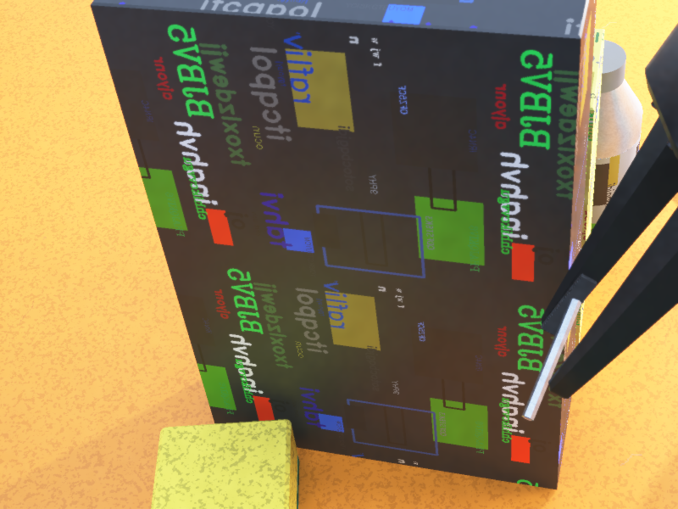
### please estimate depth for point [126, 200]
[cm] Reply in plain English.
The depth at point [126, 200] is 76.3 centimeters.

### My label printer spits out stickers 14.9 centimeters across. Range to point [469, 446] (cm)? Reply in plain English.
The range from the camera to point [469, 446] is 57.4 centimeters.

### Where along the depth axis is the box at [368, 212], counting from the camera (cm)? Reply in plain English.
Seen from the camera, the box at [368, 212] lies at a depth of 47.5 centimeters.

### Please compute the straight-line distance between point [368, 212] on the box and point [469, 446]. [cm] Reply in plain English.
Straight-line distance, point [368, 212] on the box to point [469, 446]: 15.7 centimeters.

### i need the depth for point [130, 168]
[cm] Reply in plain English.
Point [130, 168] has a depth from the camera of 78.5 centimeters.

